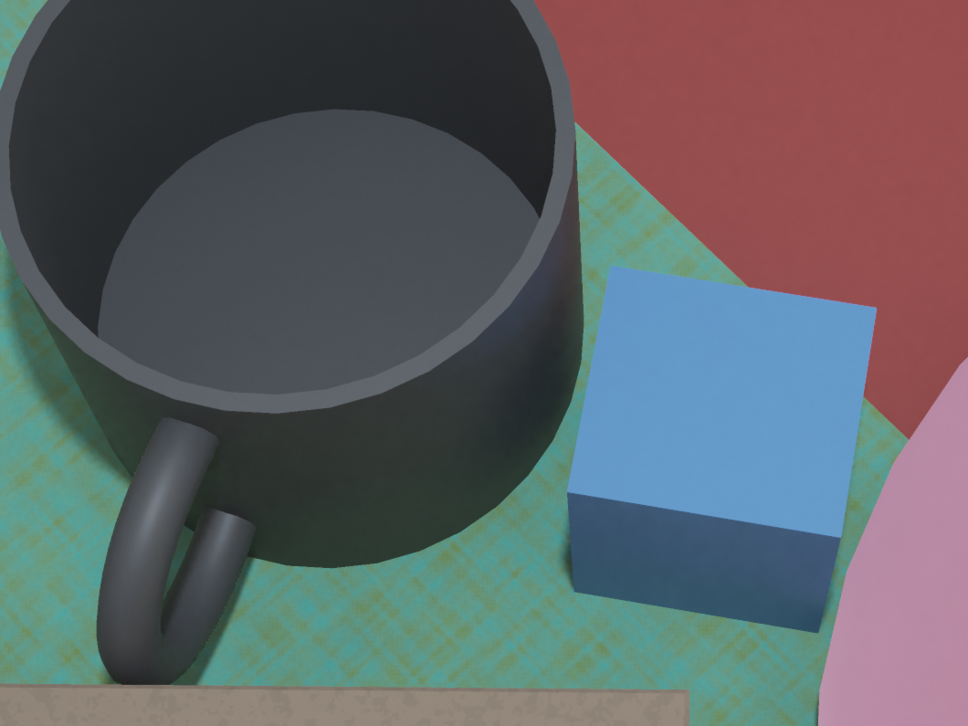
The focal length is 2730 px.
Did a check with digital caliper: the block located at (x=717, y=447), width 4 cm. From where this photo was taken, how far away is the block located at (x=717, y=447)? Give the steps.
Actual size ≈ 4.0 cm (your figure)
Endpoints: (579, 427), (850, 471)
Size in the image = √((850 − 579)² + (471 − 427)²) = 275 px
Distance from the camera = focal length × actual size ÷ size in the image = 2730 × 4.0 ÷ 275 = 39.7 cm
